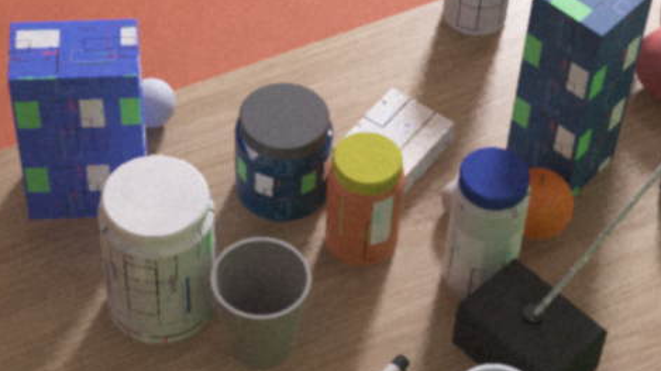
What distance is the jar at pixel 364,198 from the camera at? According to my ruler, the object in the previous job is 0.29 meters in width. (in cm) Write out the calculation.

Real size ≈ 5.9 cm
Endpoints: (327, 196), (401, 201)
Apparent size = √((401 − 327)² + (201 − 196)²) = 74 px
Focal length ≈ 1760 px
Depth = focal length × real size / apparent size = 1760 × 5.9 / 74 = 140.3 cm
